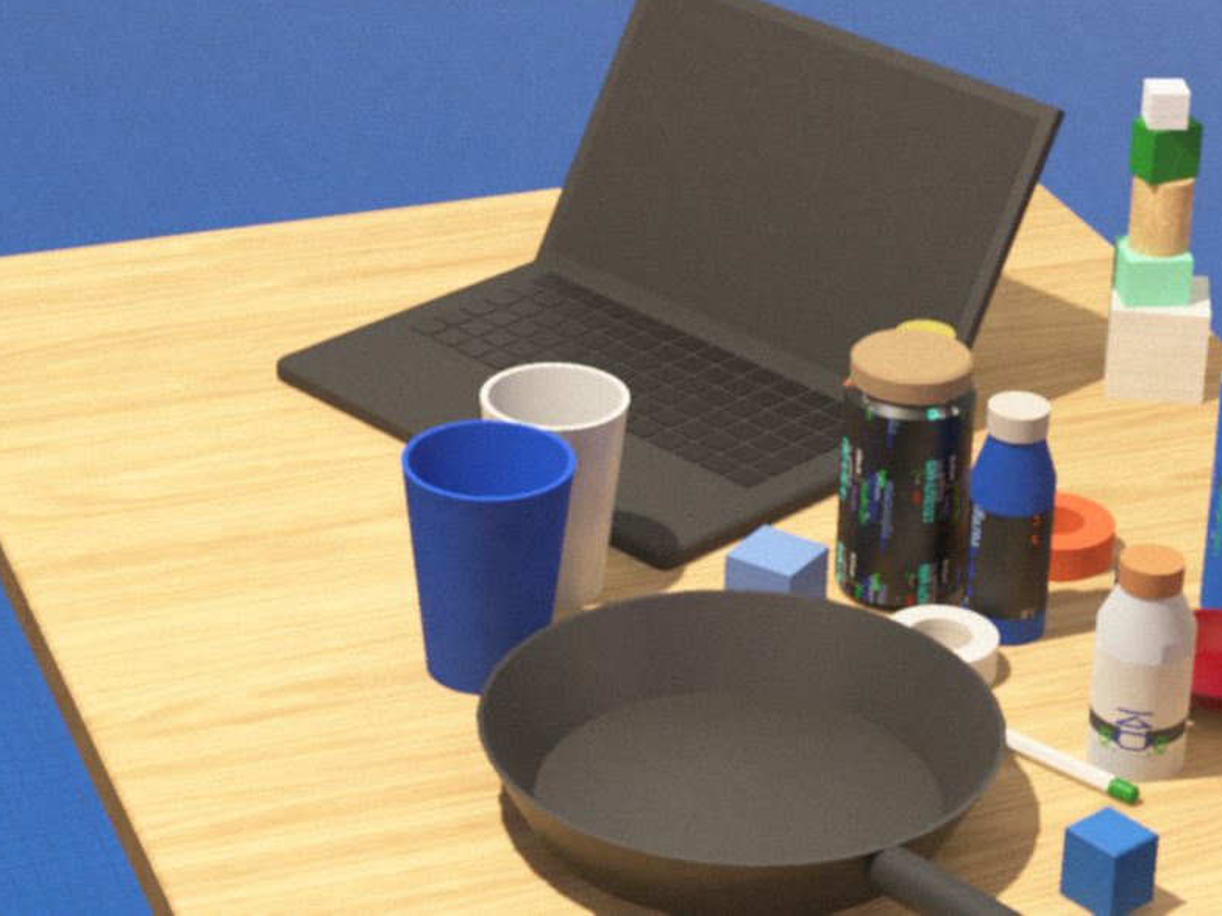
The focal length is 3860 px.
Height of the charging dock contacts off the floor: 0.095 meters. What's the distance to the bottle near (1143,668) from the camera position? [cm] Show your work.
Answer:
Physical size ≈ 4.4 cm
Edges: (1095, 658), (1191, 667)
Apparent size = √((1191 − 1095)² + (667 − 658)²) = 96 px
Depth = focal length × physical size / apparent size = 3860 × 4.4 / 96 = 176.9 cm
